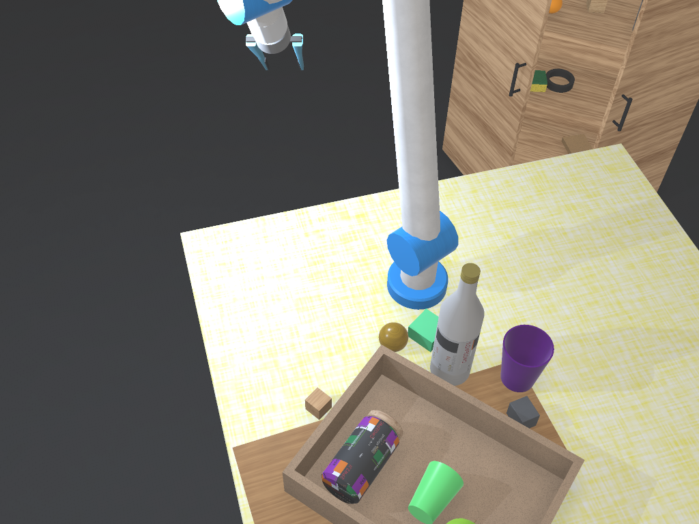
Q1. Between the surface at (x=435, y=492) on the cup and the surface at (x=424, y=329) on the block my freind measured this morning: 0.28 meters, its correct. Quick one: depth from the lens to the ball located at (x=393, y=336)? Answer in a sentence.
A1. The ball located at (x=393, y=336) is at a depth of 1.26 meters.

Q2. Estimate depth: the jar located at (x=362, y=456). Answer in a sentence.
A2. The camera is separated from the jar located at (x=362, y=456) by 1.11 meters.

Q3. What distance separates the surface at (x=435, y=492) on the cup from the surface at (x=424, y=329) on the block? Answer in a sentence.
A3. The surface at (x=435, y=492) on the cup and the surface at (x=424, y=329) on the block are 0.28 meters apart.

